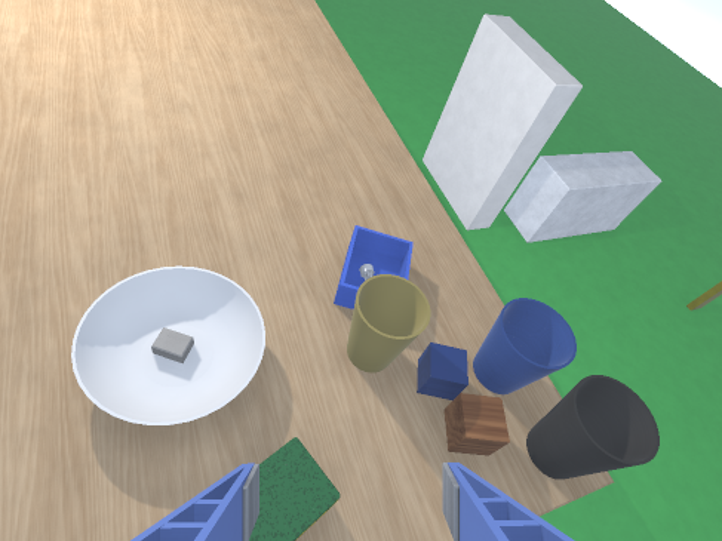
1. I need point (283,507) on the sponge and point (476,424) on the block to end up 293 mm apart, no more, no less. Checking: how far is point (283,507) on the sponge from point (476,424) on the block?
I'd say 212 mm.
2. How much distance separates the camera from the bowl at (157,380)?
462 mm.
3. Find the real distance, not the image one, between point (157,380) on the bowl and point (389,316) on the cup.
They're about 265 mm apart.
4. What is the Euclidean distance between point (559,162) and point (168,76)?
roughly 1677 mm
